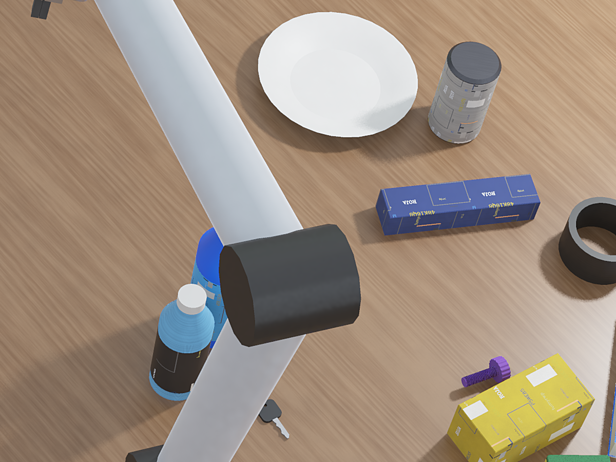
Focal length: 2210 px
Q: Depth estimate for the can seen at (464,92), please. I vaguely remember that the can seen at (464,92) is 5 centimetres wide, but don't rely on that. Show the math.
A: Physical size ~ 6.4 cm
Opposite edges: (438, 84), (489, 101)
Size in pixels = sqrt((489 - 438)**2 + (101 - 84)**2) = 54 px
Distance from the camera = focal length * physical size / size in pixels = 2210 * 6.4 / 54 = 261.9 cm
